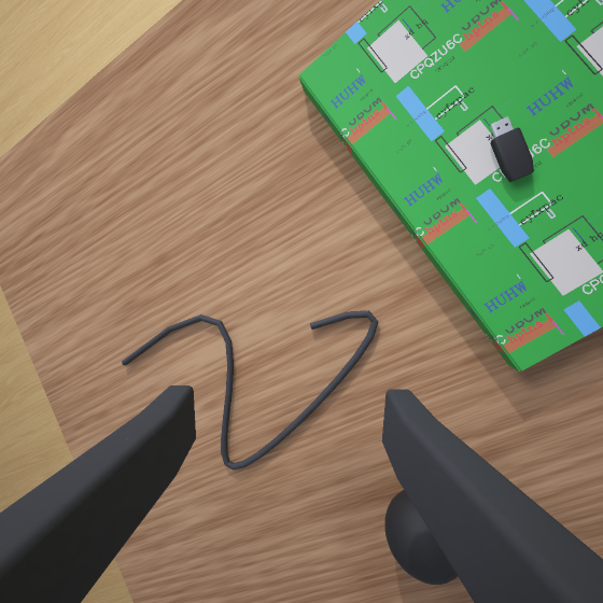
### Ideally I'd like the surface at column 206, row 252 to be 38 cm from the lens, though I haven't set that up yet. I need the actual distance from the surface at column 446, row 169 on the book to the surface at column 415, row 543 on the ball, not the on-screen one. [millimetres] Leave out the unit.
179

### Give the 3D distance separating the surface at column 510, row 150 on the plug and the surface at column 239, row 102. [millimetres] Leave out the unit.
155

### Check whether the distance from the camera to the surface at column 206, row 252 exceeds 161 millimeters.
yes

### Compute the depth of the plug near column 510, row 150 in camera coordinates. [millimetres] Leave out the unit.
142

